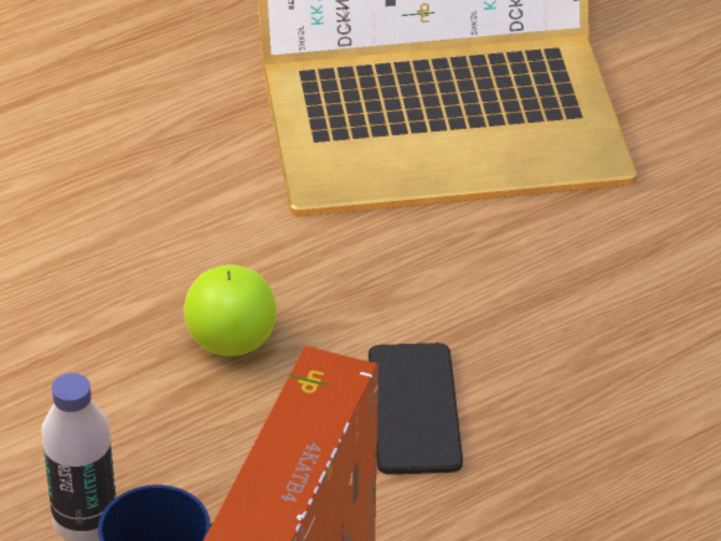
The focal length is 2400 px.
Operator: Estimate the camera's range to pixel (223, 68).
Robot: ~2.4 m
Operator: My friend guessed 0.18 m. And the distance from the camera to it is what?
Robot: ~2.4 m
